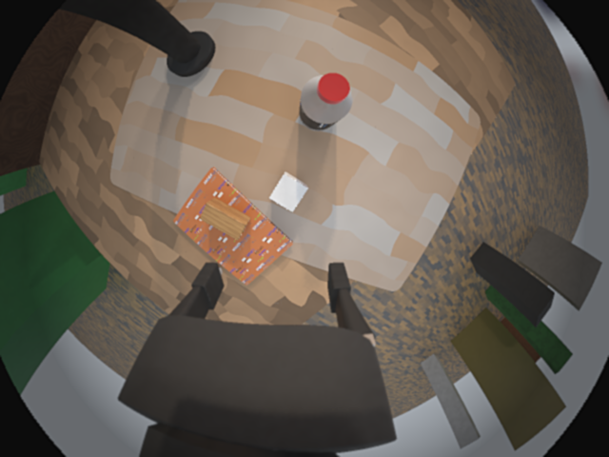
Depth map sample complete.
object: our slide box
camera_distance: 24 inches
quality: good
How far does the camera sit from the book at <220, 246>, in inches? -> 14
